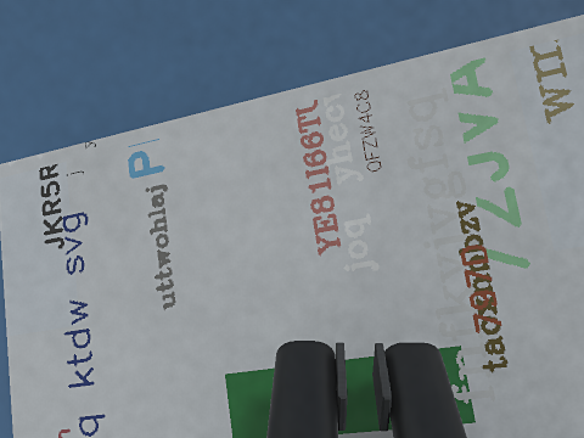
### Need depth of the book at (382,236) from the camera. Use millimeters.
127 millimeters

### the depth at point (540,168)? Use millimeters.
118 millimeters

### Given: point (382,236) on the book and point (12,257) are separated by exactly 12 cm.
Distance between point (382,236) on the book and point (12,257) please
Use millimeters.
120 millimeters

